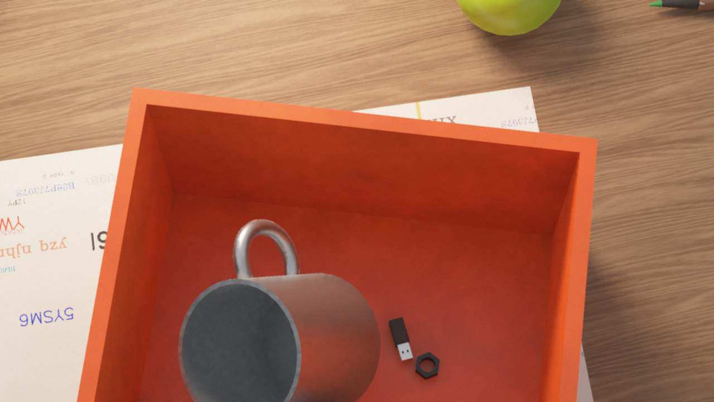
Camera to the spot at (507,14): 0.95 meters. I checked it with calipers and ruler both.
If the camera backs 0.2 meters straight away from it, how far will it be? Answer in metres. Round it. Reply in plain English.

That would be 1.15 meters.

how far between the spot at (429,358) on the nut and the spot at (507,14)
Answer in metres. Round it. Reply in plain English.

It comes to 0.19 meters.

